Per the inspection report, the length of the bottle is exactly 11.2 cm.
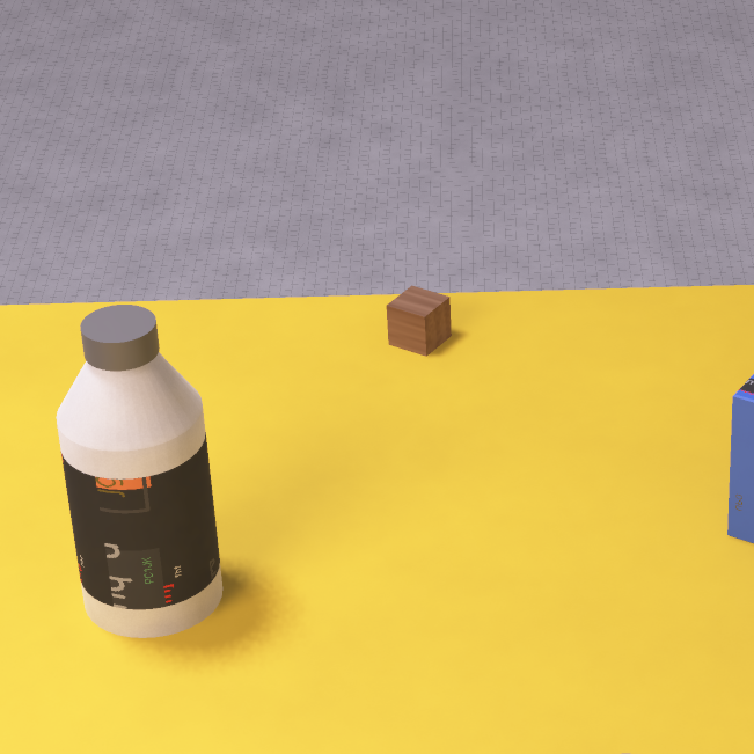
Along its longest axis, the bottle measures 11.2 cm.
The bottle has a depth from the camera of 73.6 cm.
